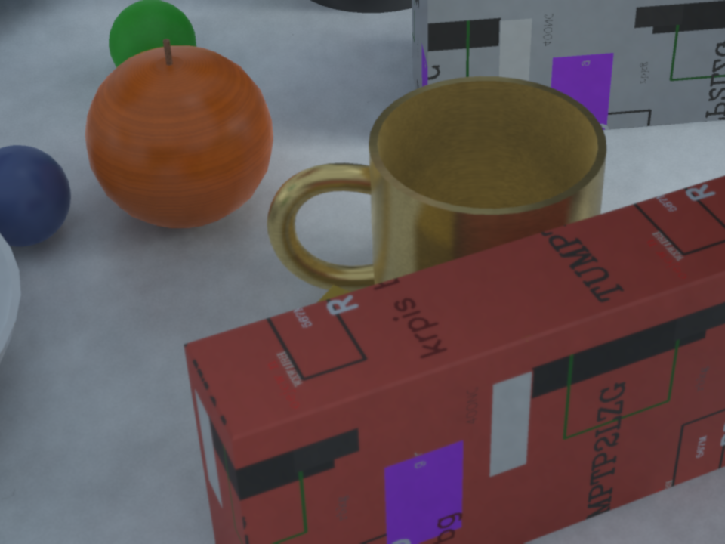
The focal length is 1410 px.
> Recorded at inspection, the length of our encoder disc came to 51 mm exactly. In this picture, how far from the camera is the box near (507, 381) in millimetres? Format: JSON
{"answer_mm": 391}
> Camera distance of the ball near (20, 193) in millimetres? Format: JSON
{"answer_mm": 537}
